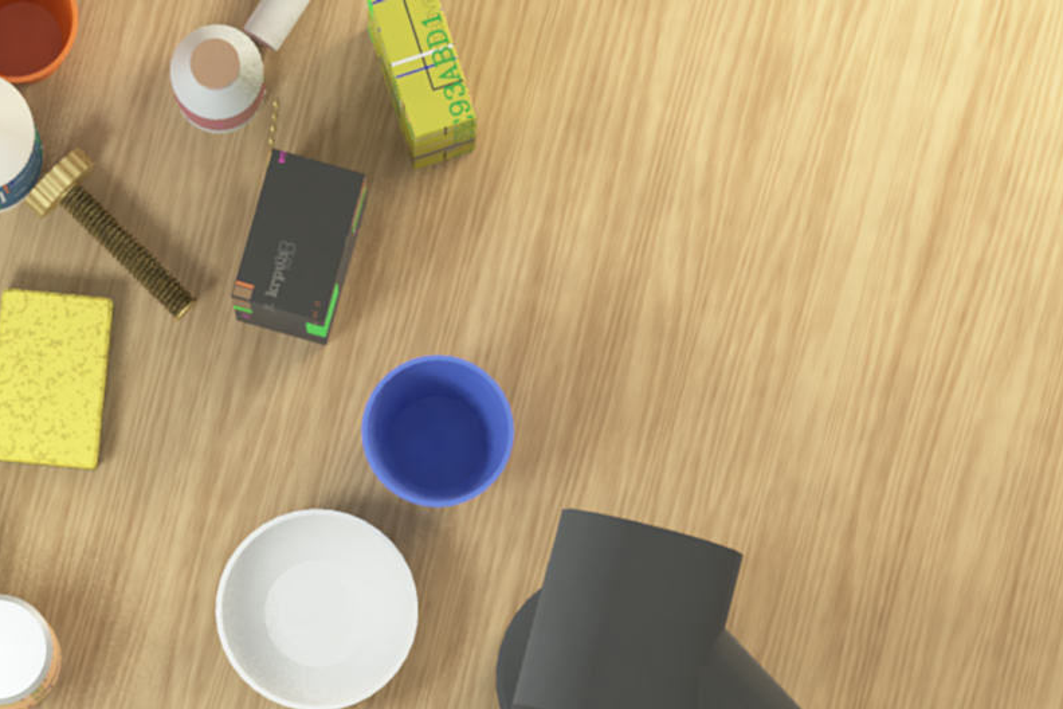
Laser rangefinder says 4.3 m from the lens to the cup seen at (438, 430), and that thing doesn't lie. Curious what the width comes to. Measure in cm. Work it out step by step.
Depth = 430.0 cm (from the question)
Edge pixels: (384, 484), (490, 377)
Apparent span = √((490 - 384)² + (484 - 377)²) = 151 px
Focal length ≈ 8190 px
Actual span = depth · apparent span / focal length = 430.0 · 151 / 8190 = 7.9 cm
